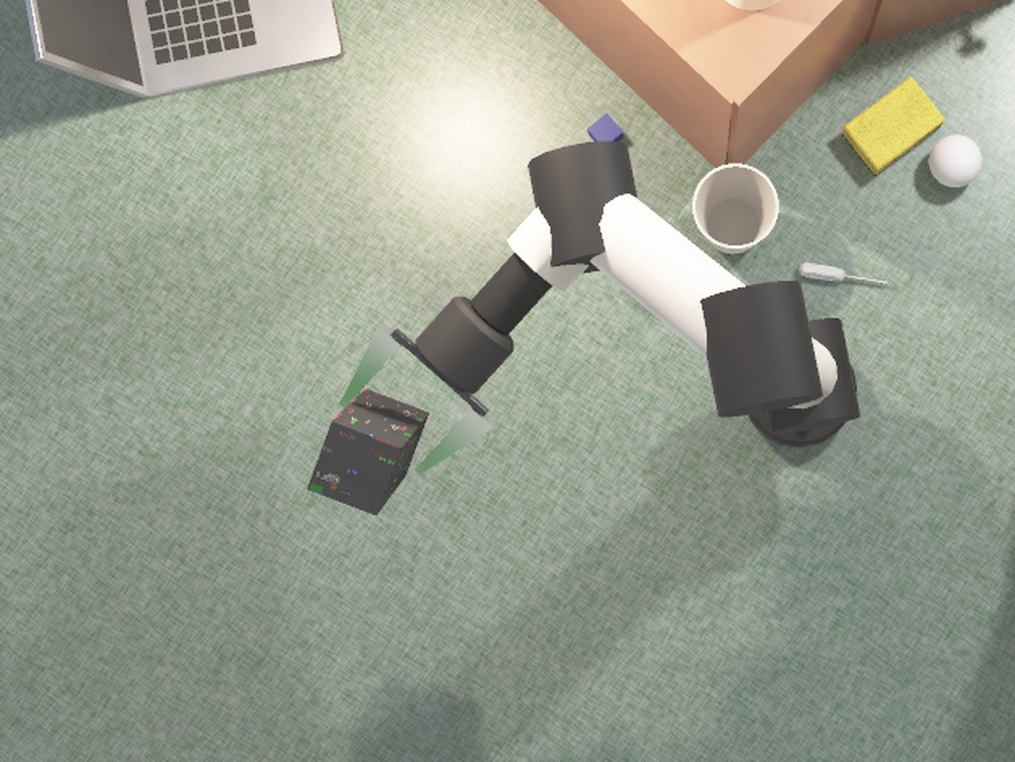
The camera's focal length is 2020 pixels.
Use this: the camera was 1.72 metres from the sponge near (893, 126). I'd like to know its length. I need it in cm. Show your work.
Distance from the camera ~ 172.0 cm (your figure)
Edges: (857, 153), (928, 99)
Span in the image = sqrt((928 - 857)**2 + (153 - 99)**2) = 89 px
Physical span = distance from the camera * span in the image / focal length = 172.0 * 89 / 2020 = 7.6 cm
